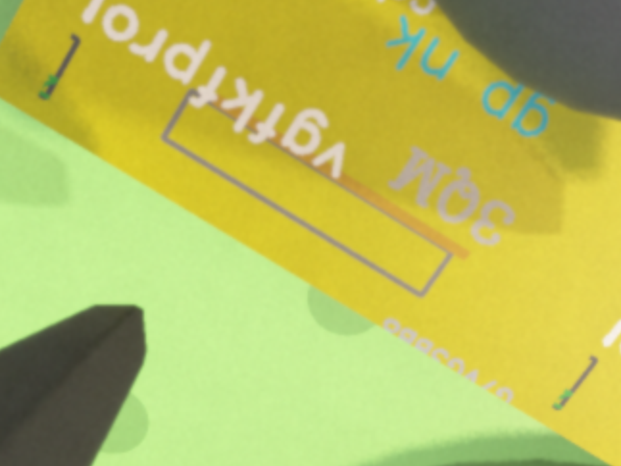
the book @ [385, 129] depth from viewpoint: 5 inches
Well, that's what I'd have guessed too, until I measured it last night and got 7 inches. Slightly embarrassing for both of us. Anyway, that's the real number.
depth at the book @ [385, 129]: 7 inches
